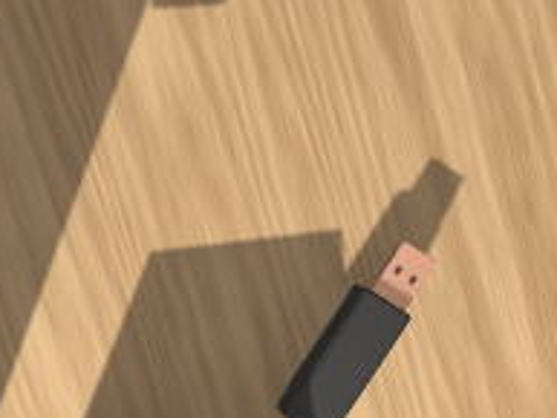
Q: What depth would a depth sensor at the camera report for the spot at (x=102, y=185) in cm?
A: 18.1 cm
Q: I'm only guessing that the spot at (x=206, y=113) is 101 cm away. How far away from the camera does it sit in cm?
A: 18.4 cm
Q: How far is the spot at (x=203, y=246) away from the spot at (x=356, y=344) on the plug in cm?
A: 3.7 cm
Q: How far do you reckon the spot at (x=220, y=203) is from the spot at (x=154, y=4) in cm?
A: 4.3 cm
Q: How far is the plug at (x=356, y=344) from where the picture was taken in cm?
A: 17.8 cm
